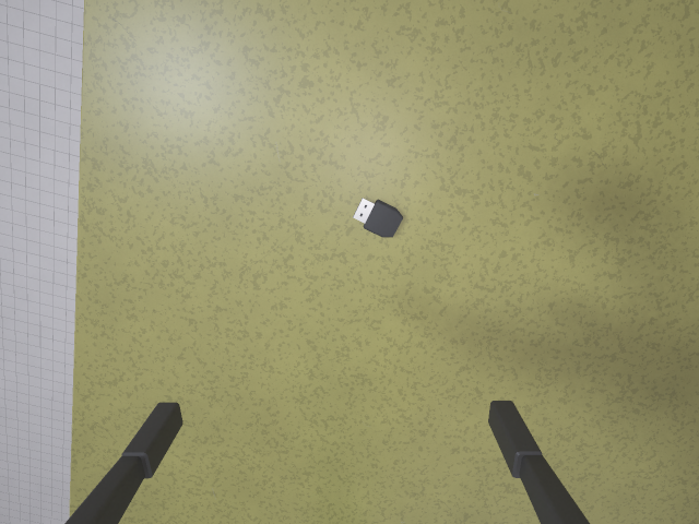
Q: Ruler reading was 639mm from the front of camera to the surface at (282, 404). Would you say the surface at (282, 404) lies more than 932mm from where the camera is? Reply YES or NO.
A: NO
